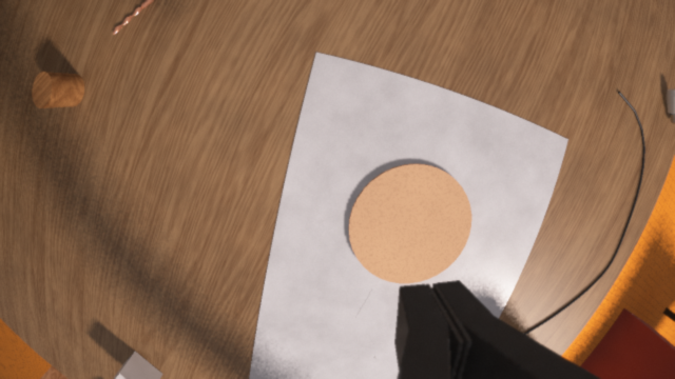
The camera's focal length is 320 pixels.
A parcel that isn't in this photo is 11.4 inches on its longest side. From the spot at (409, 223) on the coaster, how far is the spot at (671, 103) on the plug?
The distance is about 14.1 inches.

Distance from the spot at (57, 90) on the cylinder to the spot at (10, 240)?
Around 10.3 inches.

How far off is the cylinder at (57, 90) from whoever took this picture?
That's 7.2 inches.

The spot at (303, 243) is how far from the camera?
Roughly 9.9 inches from the viewpoint.

